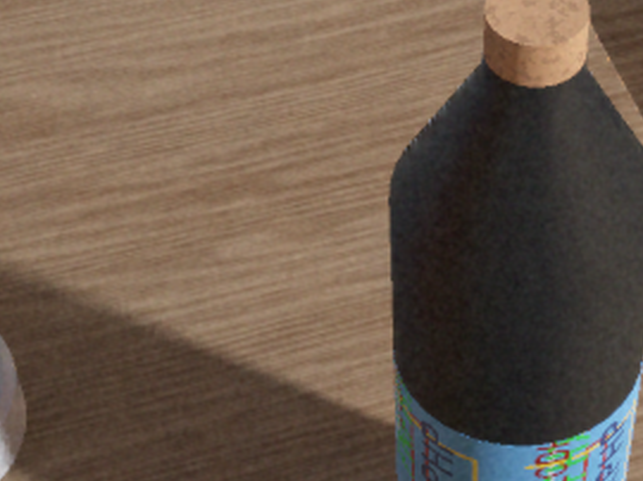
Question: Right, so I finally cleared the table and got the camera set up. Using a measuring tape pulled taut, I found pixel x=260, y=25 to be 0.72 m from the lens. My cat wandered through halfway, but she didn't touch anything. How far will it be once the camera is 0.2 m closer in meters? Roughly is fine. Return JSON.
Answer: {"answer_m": 0.52}

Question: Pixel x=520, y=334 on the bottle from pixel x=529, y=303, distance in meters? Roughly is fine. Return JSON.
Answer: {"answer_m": 0.01}

